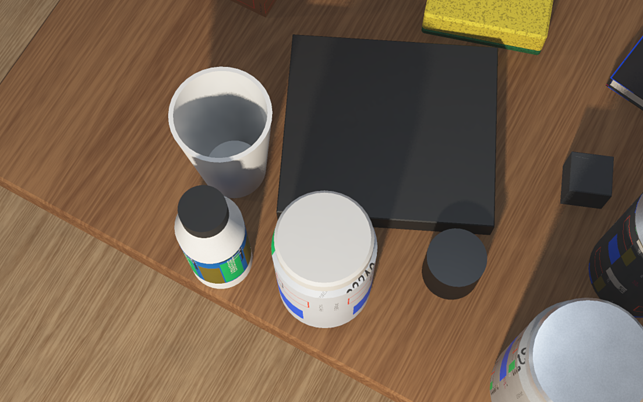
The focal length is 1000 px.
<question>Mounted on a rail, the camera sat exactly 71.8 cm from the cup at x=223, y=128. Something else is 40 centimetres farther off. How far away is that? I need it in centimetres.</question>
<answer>111.8 centimetres.</answer>
